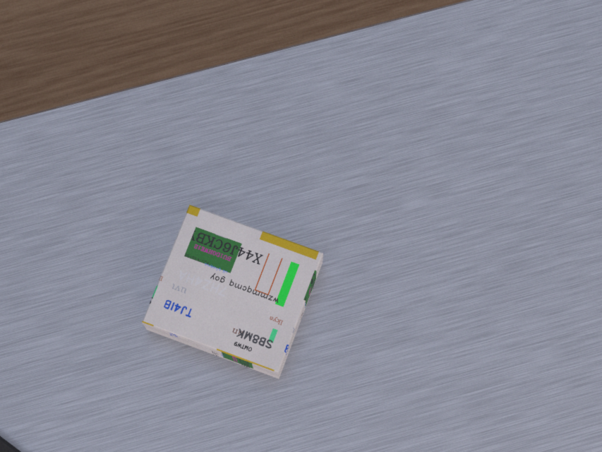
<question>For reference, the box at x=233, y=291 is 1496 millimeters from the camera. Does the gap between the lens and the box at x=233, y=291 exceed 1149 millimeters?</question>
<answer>Yes.</answer>
